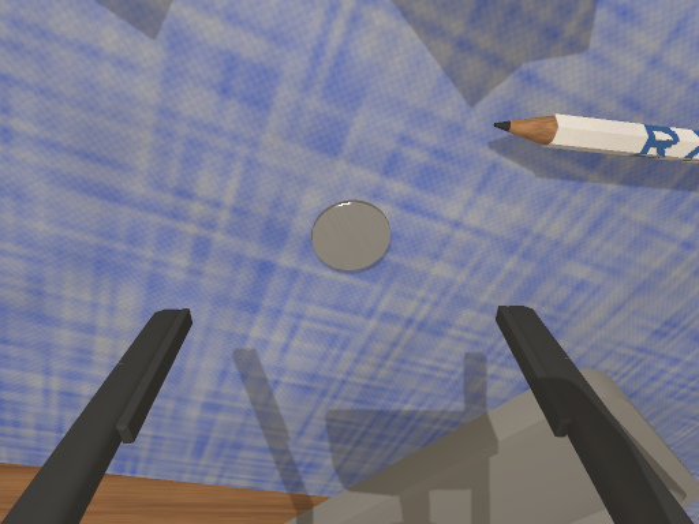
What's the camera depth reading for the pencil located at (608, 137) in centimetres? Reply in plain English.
The depth at the pencil located at (608, 137) is 10 centimetres.
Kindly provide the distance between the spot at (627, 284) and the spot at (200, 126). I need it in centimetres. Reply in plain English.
The straight-line distance between the spot at (627, 284) and the spot at (200, 126) is 15 centimetres.
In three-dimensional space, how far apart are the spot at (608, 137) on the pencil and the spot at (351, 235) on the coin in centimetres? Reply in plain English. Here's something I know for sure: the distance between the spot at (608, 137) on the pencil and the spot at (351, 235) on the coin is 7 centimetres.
Measured point to point, the spot at (608, 137) on the pencil and the spot at (351, 235) on the coin are 7 centimetres apart.
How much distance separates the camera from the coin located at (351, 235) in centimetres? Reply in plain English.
The coin located at (351, 235) is at a depth of 12 centimetres.
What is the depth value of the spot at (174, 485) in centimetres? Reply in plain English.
The camera is separated from the spot at (174, 485) by 19 centimetres.
